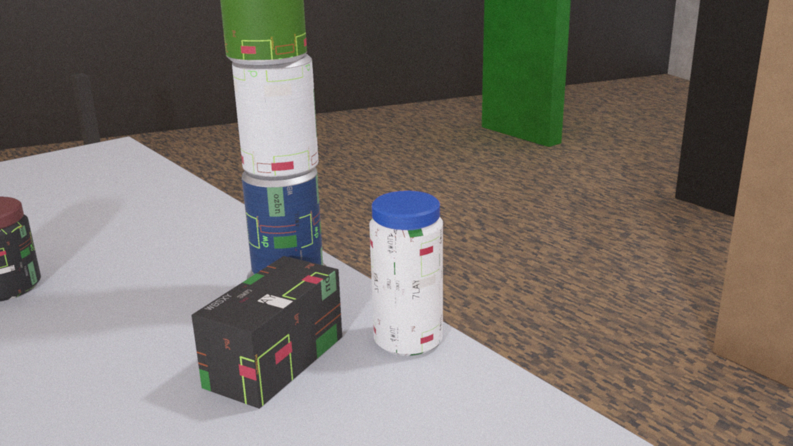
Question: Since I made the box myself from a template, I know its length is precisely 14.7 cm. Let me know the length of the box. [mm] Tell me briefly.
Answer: The longest visible dimension of the box is 147 millimetres.

